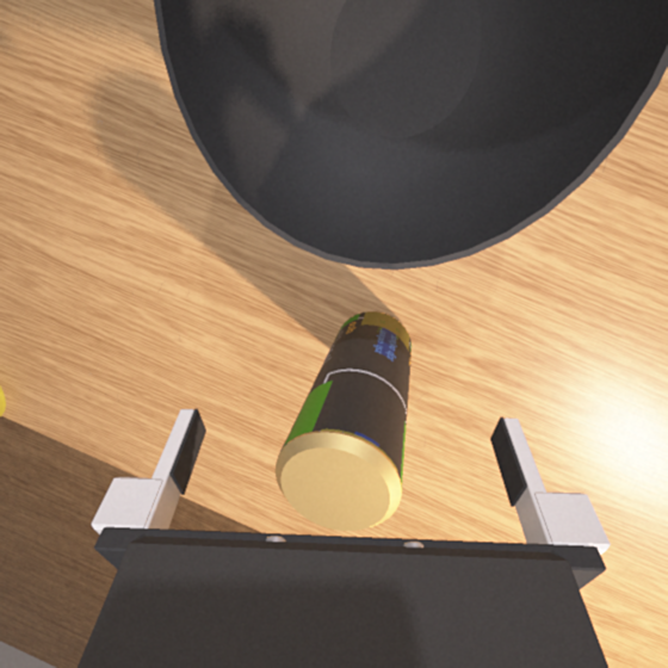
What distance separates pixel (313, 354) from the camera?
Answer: Relative to the camera, pixel (313, 354) sits at a depth of 11.3 in.
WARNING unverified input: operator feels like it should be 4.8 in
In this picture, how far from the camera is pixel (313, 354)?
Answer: The scene depth at pixel (313, 354) is 11.3 in.
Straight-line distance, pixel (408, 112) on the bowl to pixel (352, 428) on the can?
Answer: A straight line from pixel (408, 112) on the bowl to pixel (352, 428) on the can would be 6.6 in long.
